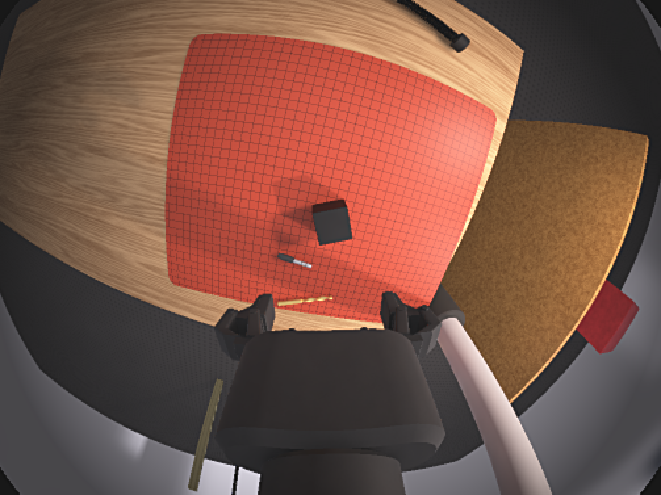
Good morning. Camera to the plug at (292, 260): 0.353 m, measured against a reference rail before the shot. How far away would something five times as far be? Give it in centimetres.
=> Going by the figure you gave, it's 176.5 centimetres.
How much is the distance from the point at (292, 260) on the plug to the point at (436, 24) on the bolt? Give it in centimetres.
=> 40 centimetres
